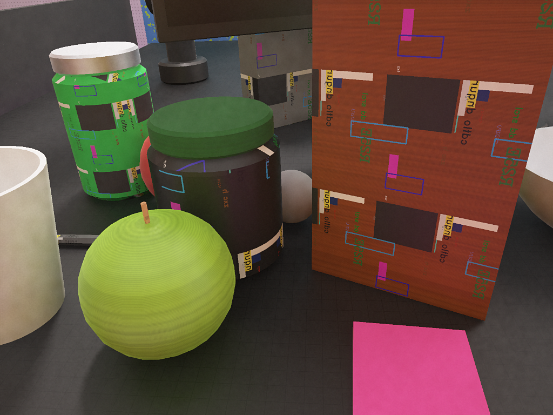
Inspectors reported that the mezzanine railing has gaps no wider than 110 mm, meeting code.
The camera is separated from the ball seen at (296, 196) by 303 mm.
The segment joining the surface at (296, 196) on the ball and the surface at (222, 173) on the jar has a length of 88 mm.
